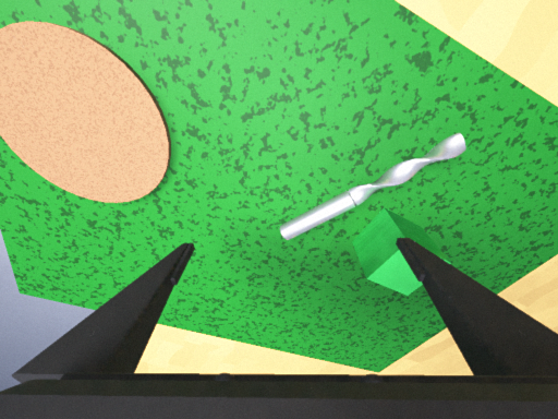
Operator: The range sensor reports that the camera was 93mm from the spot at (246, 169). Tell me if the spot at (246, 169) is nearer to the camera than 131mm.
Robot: yes
